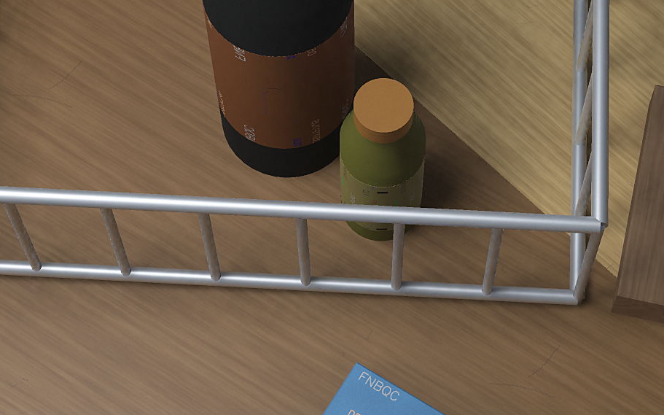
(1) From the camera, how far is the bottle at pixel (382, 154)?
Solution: 965 millimeters
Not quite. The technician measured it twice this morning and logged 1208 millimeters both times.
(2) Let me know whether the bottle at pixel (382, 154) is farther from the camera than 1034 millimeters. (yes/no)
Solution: yes
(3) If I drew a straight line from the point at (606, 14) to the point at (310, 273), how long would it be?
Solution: 272 millimeters
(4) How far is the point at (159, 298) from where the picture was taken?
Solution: 1314 millimeters
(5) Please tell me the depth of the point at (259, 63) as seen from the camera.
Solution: 1183 millimeters
